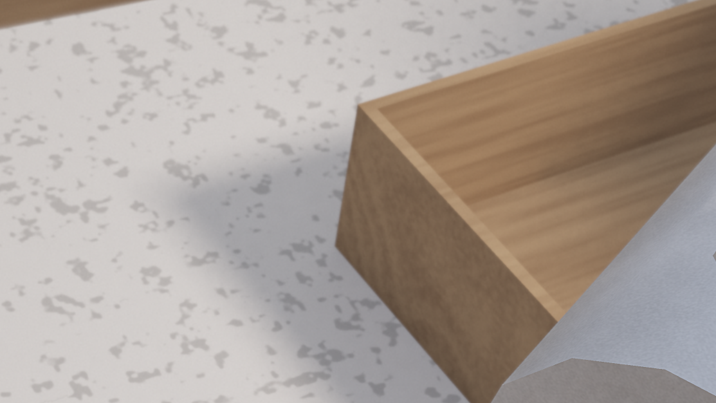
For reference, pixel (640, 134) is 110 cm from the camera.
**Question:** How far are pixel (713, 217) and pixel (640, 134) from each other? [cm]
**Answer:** 42.2cm.

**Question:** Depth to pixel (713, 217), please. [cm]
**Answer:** 68cm.

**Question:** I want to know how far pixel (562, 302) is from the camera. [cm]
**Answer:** 102.6cm.

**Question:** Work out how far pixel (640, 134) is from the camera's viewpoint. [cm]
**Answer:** 110cm.

